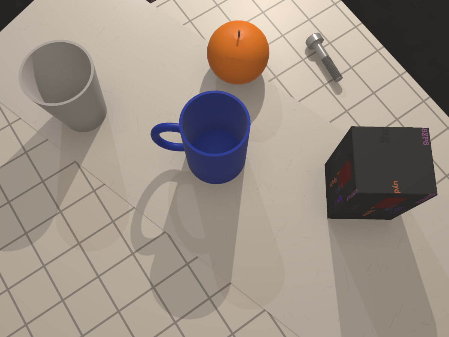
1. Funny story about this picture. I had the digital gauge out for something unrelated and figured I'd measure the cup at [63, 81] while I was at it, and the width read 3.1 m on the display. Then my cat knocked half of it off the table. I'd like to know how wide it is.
About 3.1 inches, going by the photo. Is 3.1 m a typo?
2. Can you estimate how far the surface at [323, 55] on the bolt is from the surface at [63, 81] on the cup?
13.3 inches
